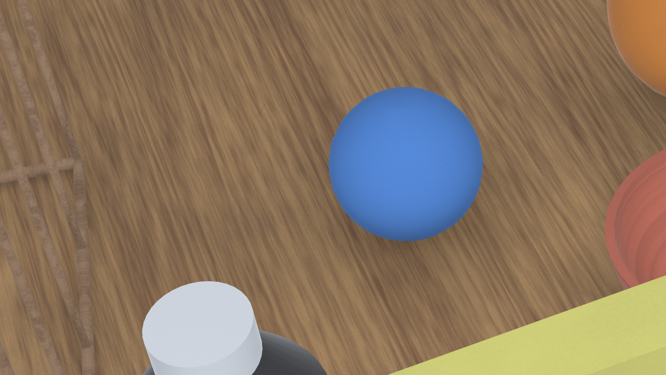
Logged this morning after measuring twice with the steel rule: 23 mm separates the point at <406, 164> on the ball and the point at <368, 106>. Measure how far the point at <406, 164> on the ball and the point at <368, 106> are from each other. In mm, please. 23 mm, as you mentioned.
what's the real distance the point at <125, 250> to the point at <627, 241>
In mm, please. 157 mm
